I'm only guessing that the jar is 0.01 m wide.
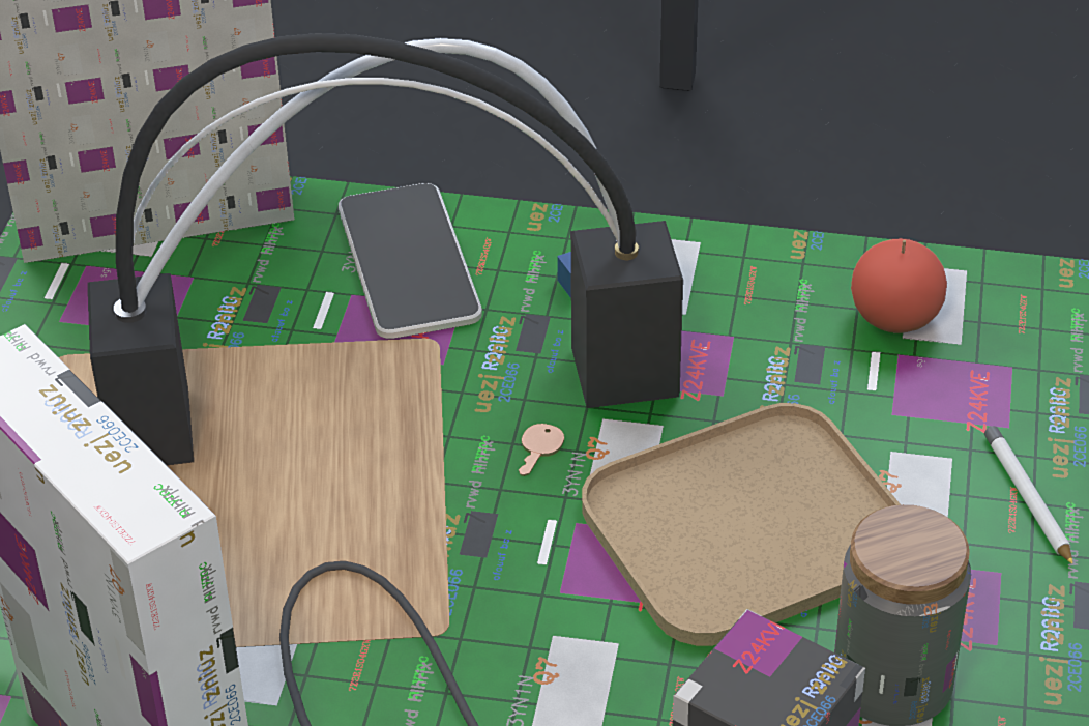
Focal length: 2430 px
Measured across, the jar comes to 0.07 m.
